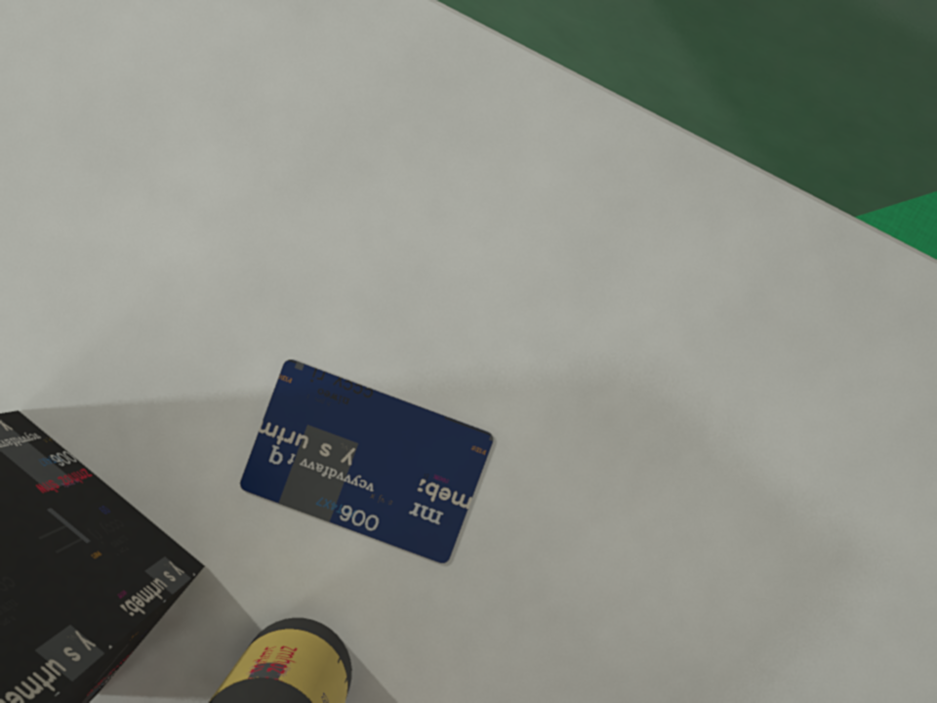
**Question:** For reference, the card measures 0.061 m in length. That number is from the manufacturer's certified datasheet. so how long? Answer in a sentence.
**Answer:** It's 0.061 m long.

